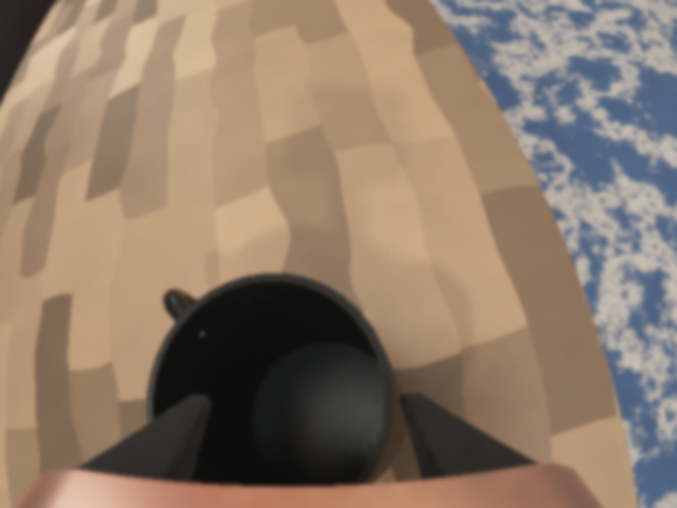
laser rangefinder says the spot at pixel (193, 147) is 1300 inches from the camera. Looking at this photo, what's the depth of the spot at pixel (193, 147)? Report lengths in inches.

Roughly 12.4 inches. The 1300 inches figure must have the wrong number or unit.

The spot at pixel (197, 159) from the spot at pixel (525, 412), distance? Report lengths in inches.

11 inches

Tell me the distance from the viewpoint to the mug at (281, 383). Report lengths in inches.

8.6 inches

